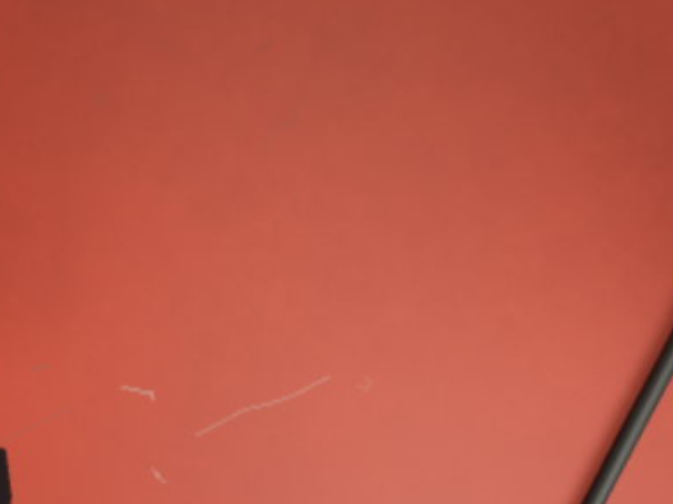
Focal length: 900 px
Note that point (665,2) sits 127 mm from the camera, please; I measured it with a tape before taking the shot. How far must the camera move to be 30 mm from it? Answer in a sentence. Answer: Going by the figure you gave, it's 97 mm.
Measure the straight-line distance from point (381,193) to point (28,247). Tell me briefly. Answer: 54 mm
